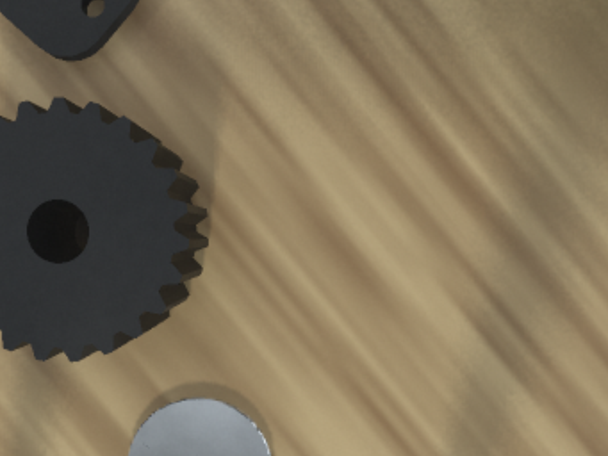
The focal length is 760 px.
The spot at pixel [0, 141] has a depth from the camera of 108 mm.
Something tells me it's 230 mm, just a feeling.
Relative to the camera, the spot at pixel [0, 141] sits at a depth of 108 mm.
